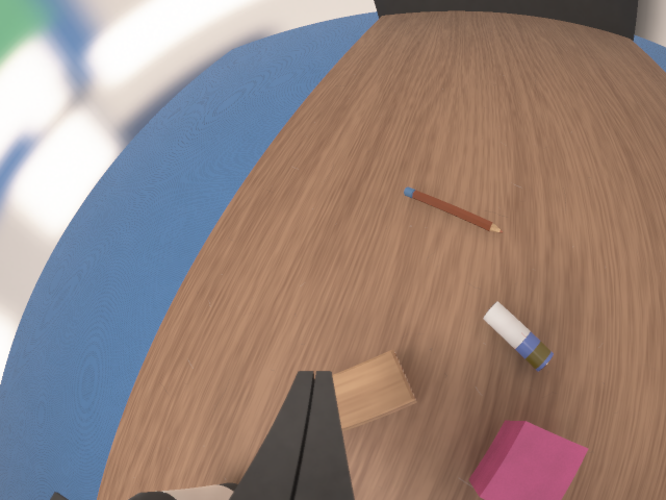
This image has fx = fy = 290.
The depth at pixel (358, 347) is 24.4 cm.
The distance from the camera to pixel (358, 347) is 24.4 cm.
